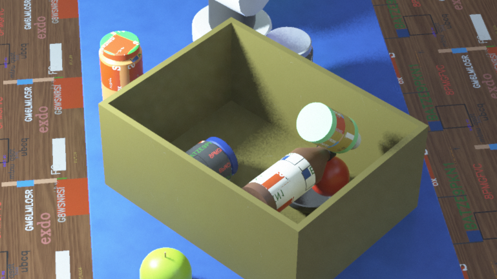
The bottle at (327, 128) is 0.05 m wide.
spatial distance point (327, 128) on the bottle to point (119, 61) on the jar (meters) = 0.37
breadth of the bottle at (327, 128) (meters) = 0.05
